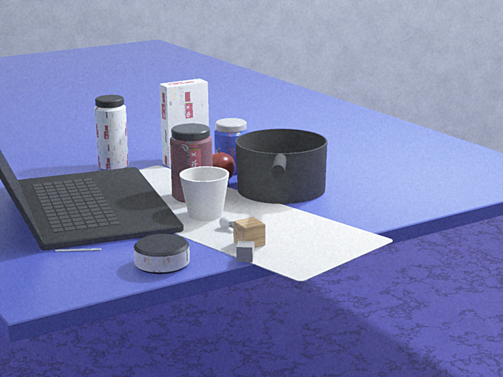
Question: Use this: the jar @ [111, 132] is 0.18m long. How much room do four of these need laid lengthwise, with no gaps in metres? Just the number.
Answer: 0.72

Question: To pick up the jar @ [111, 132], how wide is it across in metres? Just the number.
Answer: 0.07

